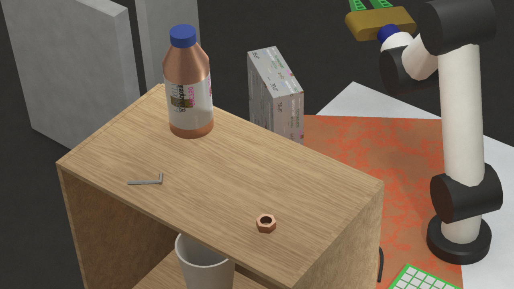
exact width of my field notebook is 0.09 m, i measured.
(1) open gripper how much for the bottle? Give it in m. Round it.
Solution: 0.05 m.
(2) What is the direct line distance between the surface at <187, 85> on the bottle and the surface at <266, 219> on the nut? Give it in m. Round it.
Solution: 0.18 m.
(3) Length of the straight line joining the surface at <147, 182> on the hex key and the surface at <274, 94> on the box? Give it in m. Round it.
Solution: 0.78 m.
